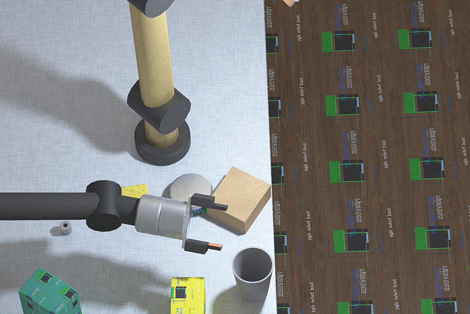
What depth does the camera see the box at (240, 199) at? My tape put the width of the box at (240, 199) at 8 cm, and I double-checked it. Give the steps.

Real size ≈ 8.0 cm (as stated)
Edge pixels: (216, 188), (260, 210)
Size in pixels = √((260 - 216)² + (210 - 188)²) = 49 px
Focal length ≈ 2010 px
Distance from the camera = focal length × real size / size in pixels = 2010 × 8.0 / 49 = 328.2 cm
